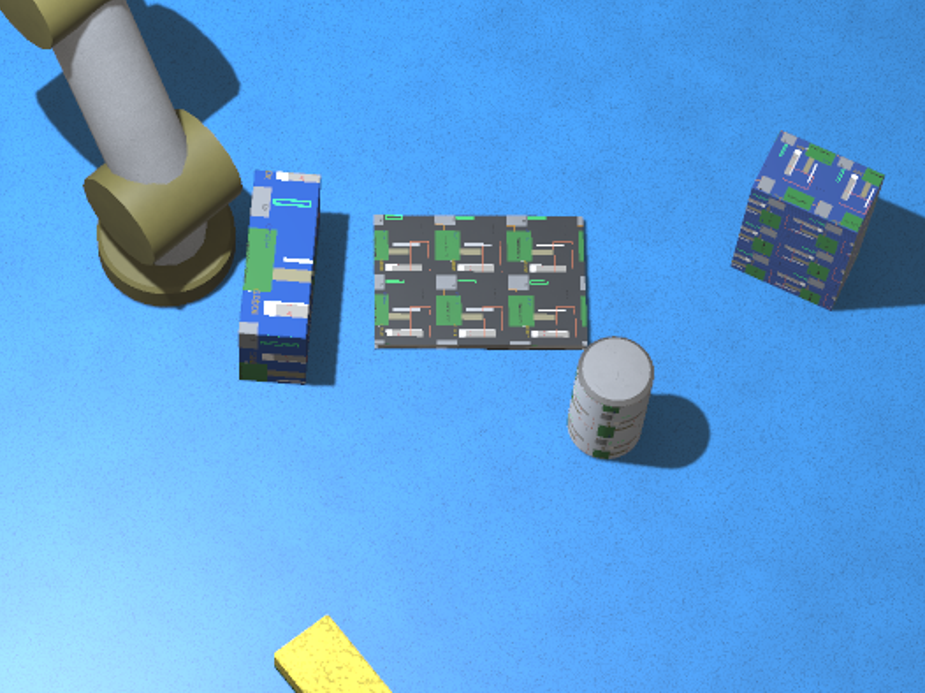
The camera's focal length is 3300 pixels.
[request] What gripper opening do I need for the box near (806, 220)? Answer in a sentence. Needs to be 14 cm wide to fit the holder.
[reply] Measured across, the box near (806, 220) comes to 10 cm.
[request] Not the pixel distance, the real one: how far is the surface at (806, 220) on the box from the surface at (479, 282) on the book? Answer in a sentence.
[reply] A straight line from the surface at (806, 220) on the box to the surface at (479, 282) on the book would be 31 cm long.
